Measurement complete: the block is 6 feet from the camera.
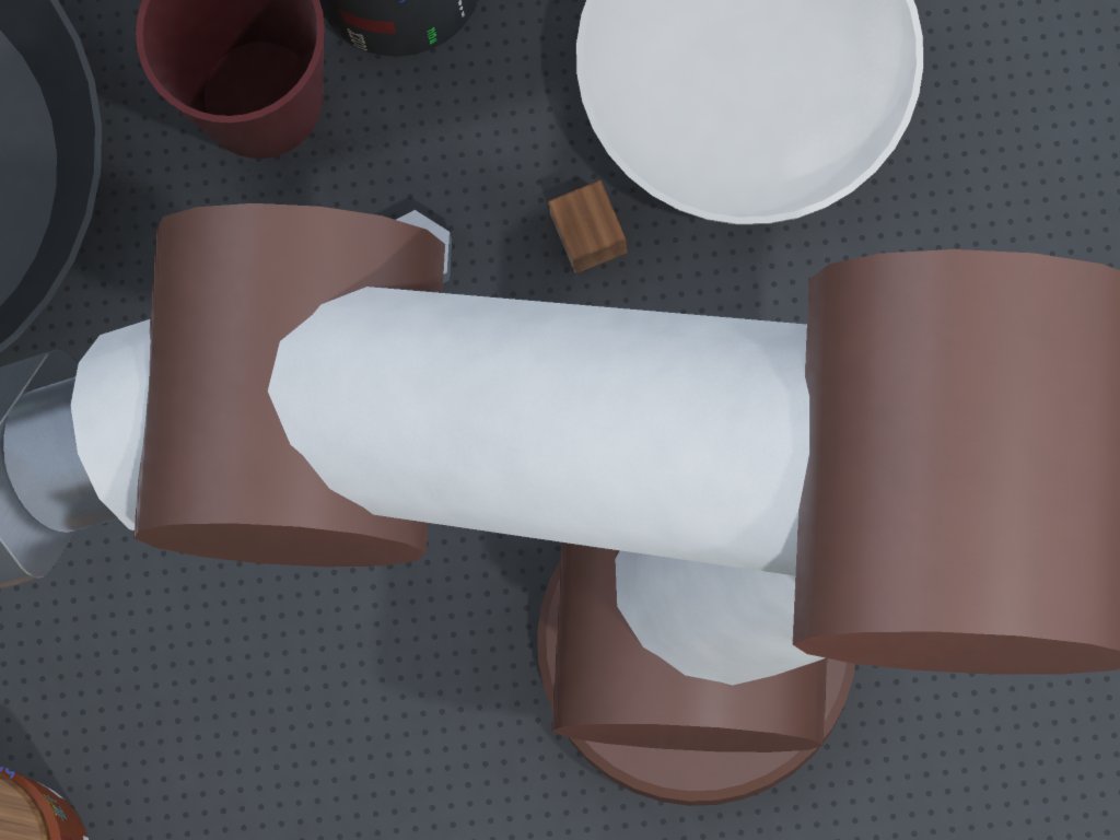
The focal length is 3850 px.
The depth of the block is 6 feet.
